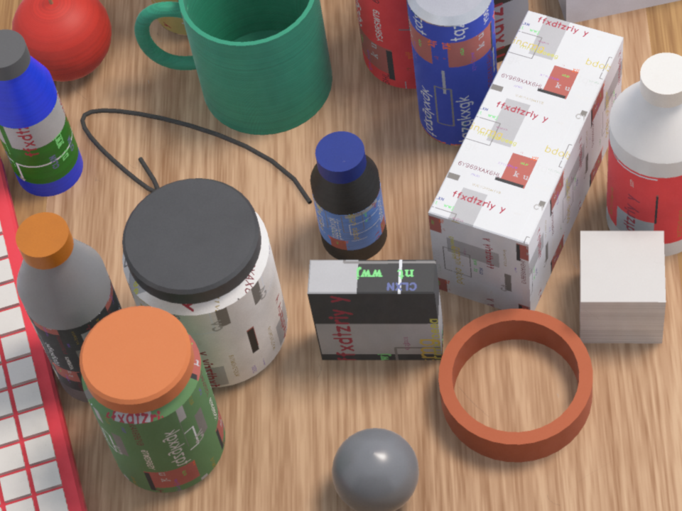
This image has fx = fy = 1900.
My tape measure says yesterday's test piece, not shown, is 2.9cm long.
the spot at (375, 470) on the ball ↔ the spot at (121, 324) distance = 16.6cm
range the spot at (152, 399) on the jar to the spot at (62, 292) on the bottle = 8.7cm
